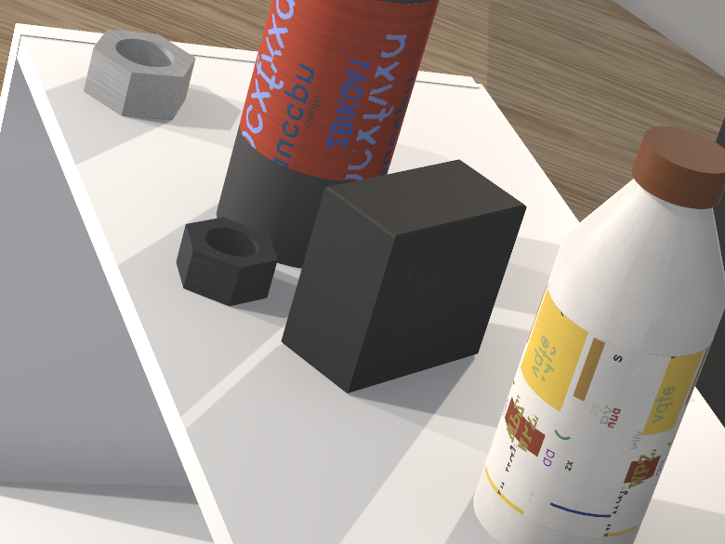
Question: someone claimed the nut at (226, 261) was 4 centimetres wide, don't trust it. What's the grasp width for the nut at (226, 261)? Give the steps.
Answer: Depth ≈ 88.2 cm
Edge pixels: (179, 248), (272, 274)
Span in pixels = √((272 − 179)² + (274 − 248)²) = 97 px
Focal length ≈ 2380 px
Physical span = depth × span in pixels / focal length = 88.2 × 97 / 2380 = 3.6 cm
